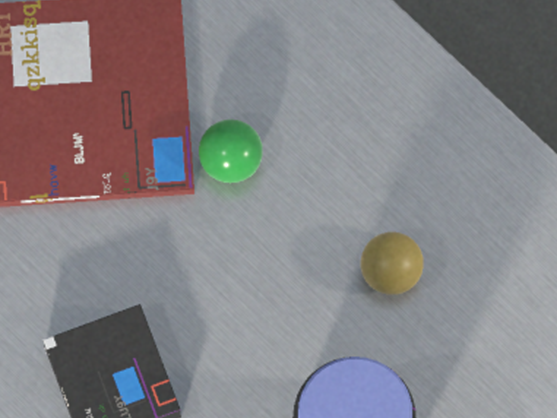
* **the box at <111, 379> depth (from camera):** 2.96 m
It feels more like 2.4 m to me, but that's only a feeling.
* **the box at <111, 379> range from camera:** 2.96 m
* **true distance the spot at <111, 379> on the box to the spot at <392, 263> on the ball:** 0.2 m
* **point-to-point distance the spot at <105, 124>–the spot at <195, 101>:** 0.07 m
